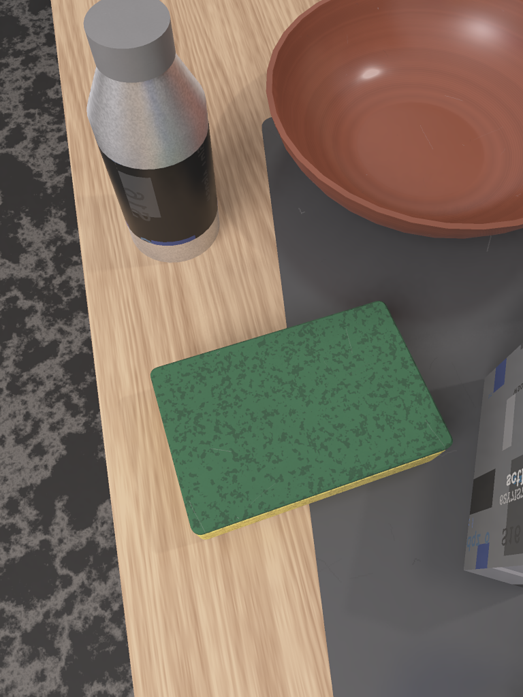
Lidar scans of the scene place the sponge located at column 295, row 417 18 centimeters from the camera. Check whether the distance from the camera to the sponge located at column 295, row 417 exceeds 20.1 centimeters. no
